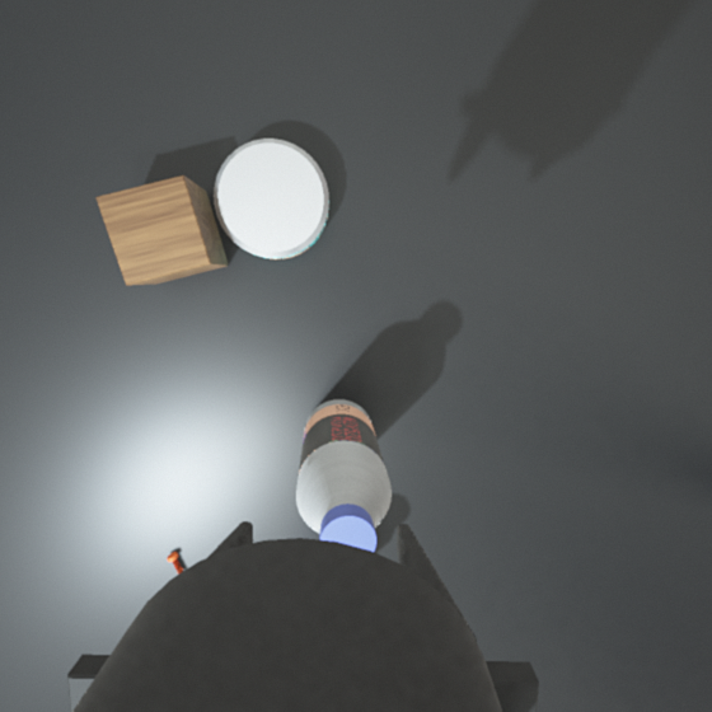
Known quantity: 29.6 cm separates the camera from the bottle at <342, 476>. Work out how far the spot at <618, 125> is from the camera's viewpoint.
~41.2 cm
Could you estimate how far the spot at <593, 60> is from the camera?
~40.1 cm
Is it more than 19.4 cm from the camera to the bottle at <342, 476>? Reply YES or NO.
YES
